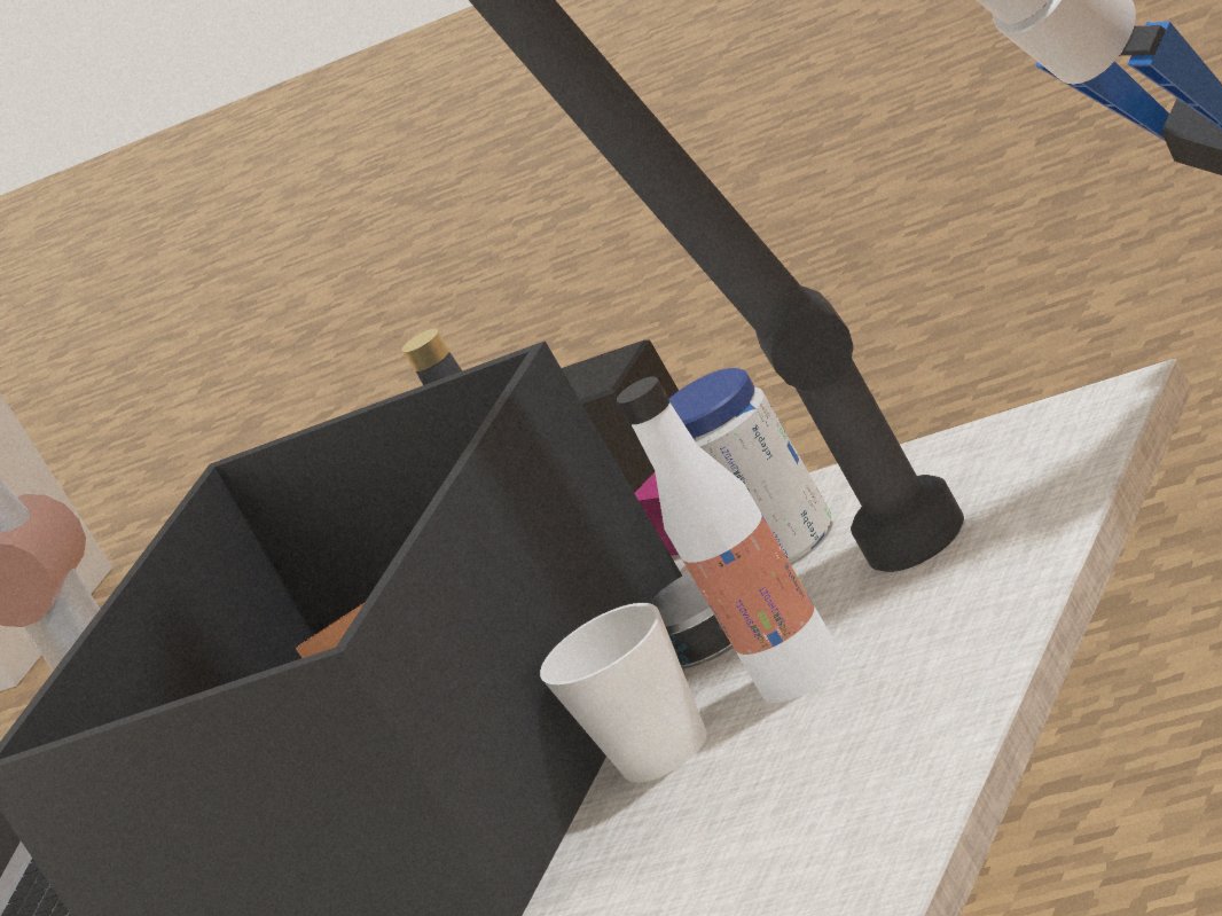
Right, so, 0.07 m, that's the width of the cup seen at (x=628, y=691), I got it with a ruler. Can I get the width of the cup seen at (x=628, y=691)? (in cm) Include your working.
Real size = 7.0 cm, as given
So the width is 7.0 cm.
